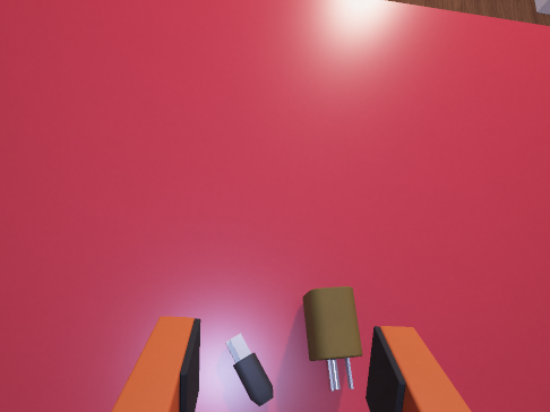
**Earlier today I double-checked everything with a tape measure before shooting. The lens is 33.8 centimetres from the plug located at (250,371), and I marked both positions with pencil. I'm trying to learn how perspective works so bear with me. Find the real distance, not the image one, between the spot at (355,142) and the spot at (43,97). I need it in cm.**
28.6 centimetres

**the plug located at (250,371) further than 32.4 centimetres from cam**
Yes

